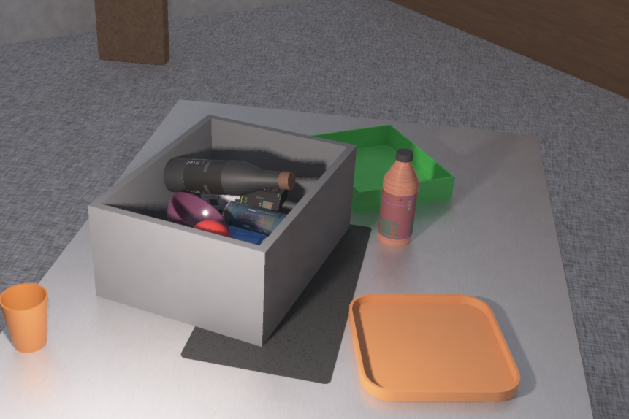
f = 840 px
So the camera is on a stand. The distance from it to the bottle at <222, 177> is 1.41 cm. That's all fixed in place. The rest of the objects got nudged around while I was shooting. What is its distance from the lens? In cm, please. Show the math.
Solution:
1.41 cm can't be right, so I'll go by the picture.
True size ≈ 5.9 cm
Opposite edges: (228, 195), (230, 160)
Apparent size = sqrt((230 - 228)^2 + (195 - 160)^2) = 35 px
Distance from the camera = focal length * true size / apparent size = 840 * 5.9 / 35 = 141.6 cm
